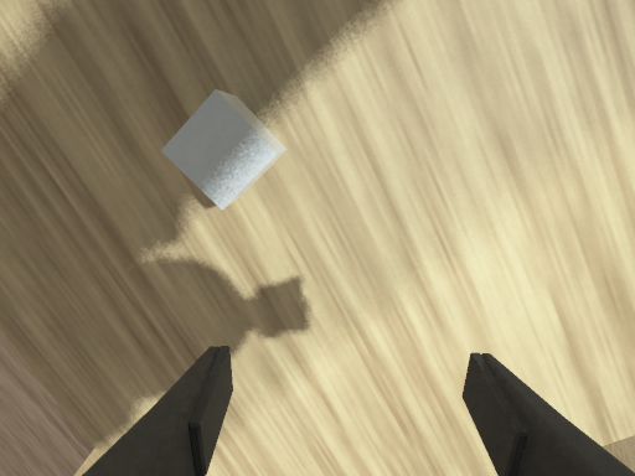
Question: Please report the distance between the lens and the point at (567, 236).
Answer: Approximately 19.5 centimeters

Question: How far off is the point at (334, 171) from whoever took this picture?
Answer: Approximately 19.1 centimeters

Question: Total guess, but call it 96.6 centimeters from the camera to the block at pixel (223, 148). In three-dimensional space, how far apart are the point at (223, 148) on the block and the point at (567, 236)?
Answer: Approximately 17.9 centimeters

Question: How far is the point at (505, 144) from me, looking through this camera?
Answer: Approximately 18.4 centimeters

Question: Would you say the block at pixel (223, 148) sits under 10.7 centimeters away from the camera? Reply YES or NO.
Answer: NO

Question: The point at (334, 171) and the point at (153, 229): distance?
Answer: Approximately 10.4 centimeters

